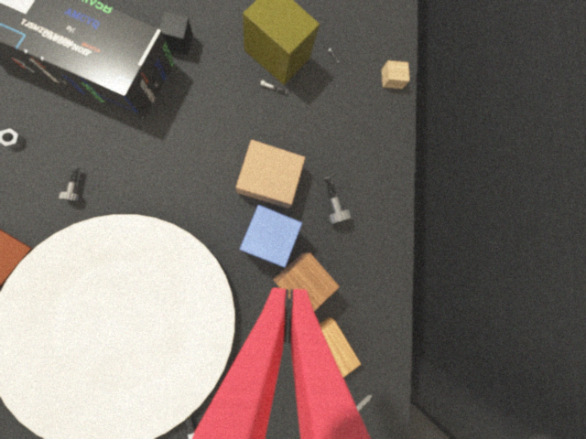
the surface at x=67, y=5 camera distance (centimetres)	32.1
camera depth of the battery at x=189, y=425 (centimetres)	33.1
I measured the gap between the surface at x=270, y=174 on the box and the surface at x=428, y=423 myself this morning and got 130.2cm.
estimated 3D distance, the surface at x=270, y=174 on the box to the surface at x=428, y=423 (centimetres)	130.2
